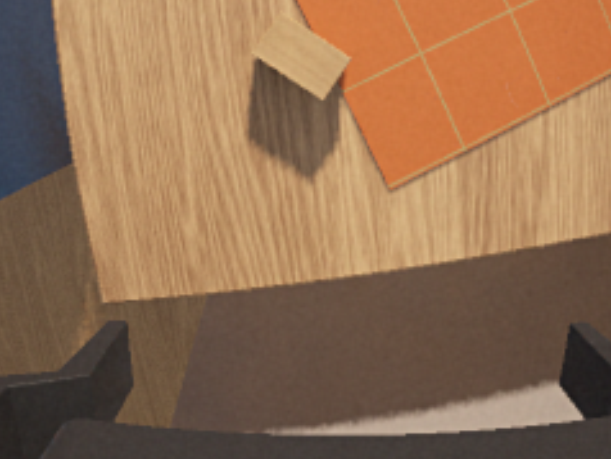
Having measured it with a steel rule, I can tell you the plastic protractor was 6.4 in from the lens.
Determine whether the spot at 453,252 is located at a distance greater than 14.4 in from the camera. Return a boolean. False
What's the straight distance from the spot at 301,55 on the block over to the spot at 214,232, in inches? 3.4
